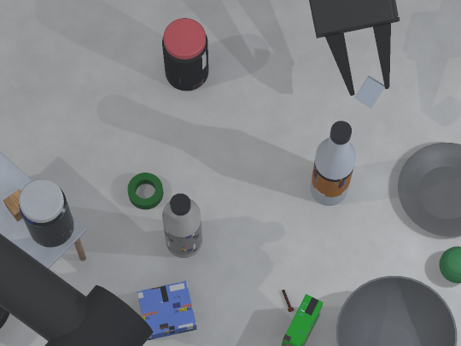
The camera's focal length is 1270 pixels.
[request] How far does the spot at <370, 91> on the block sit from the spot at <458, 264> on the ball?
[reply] Around 0.29m, point to point.
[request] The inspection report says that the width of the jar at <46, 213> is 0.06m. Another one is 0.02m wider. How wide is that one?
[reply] That comes to 0.08m.
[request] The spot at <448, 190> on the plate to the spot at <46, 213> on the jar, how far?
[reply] 0.65m
